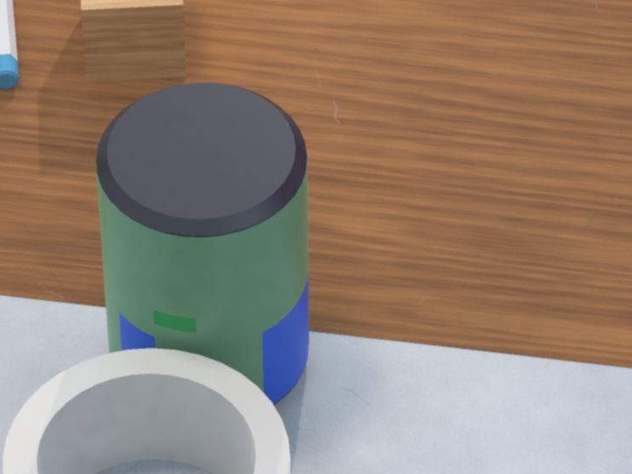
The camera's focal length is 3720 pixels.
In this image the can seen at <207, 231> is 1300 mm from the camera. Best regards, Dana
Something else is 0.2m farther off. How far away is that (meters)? 1.5
